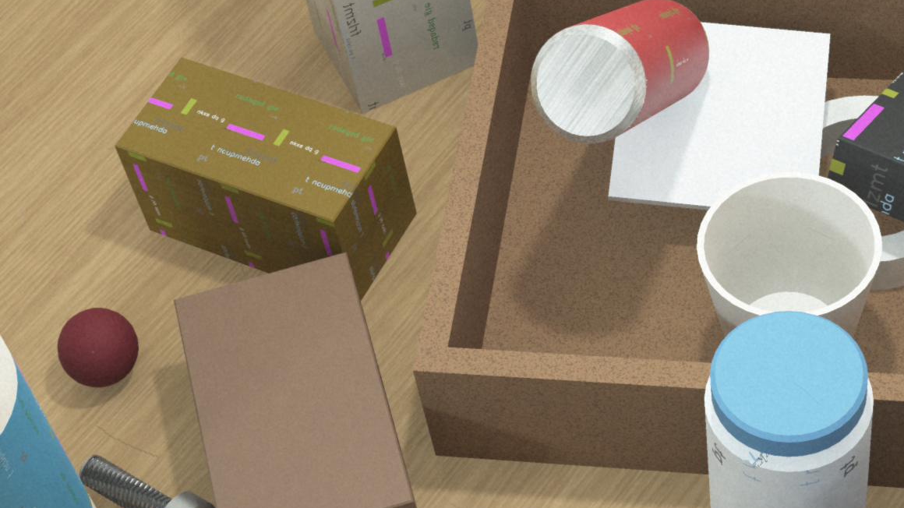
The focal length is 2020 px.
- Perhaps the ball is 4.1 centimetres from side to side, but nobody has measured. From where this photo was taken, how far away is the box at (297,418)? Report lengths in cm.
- Around 93.2 centimetres
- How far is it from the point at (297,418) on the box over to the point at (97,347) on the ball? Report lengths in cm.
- Around 12.2 centimetres
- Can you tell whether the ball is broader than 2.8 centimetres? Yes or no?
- Yes
